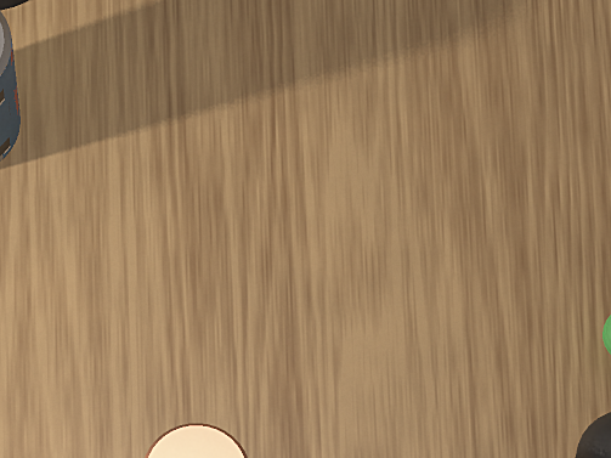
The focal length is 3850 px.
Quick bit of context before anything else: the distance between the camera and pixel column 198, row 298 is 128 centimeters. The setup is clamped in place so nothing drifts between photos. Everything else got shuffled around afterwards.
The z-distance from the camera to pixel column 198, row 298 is 128 centimeters.
